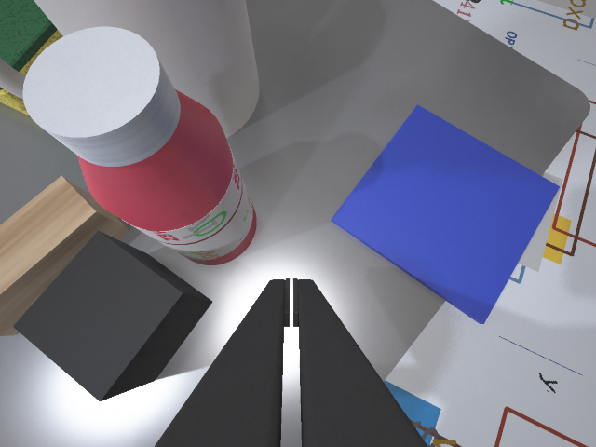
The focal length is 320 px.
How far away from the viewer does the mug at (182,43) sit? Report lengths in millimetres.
124mm
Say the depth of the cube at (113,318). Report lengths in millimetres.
118mm
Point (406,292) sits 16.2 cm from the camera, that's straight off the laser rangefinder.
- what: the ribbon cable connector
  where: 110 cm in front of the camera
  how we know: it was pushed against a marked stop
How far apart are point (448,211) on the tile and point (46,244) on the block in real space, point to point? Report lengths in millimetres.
191mm
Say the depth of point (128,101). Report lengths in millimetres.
70mm
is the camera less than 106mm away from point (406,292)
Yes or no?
No
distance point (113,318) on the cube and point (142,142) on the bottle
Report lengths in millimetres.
74mm
